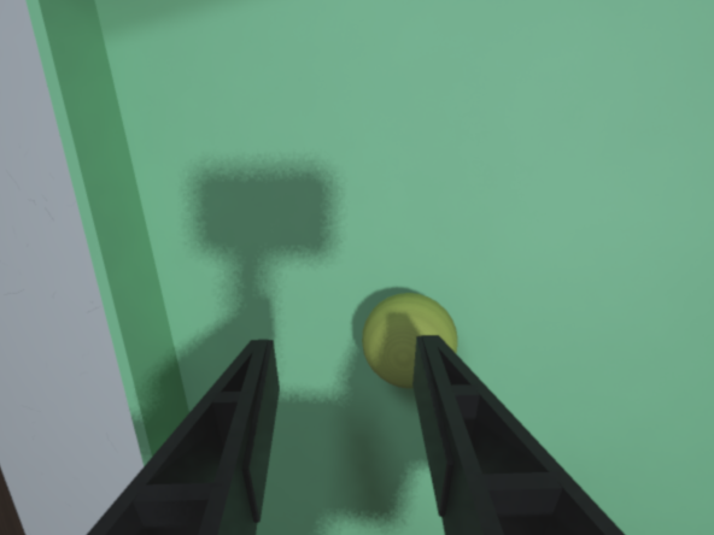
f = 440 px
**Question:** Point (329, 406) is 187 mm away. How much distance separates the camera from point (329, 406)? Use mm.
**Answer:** 187 mm.

